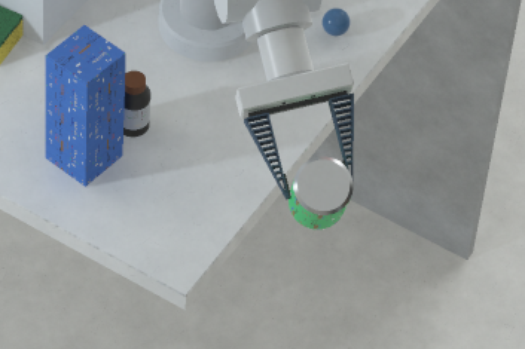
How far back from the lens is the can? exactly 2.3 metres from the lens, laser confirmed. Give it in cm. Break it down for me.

Depth ≈ 230.0 cm, as given
There's nothing to calculate: the depth is 230.0 cm.
